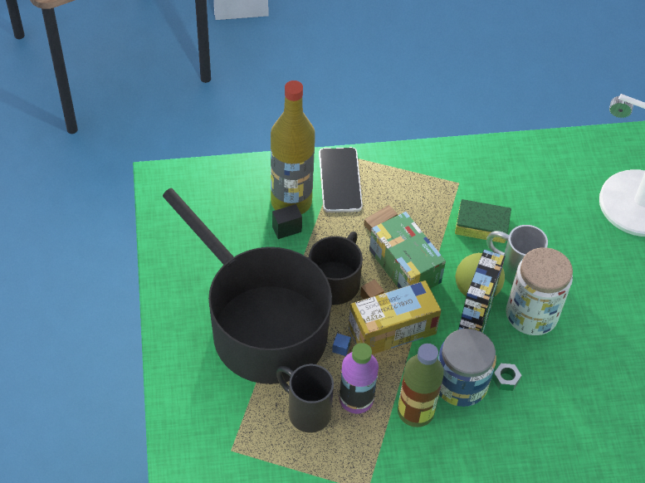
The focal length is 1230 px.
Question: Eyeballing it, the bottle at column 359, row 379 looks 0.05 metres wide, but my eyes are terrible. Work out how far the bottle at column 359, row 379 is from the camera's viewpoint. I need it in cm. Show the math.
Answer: Physical size ≈ 5.4 cm
Edge pixels: (341, 376), (376, 380)
Apparent size = sqrt((376 - 341)^2 + (380 - 376)^2) = 35 px
Depth = focal length * physical size / apparent size = 1230 * 5.4 / 35 = 189.8 cm
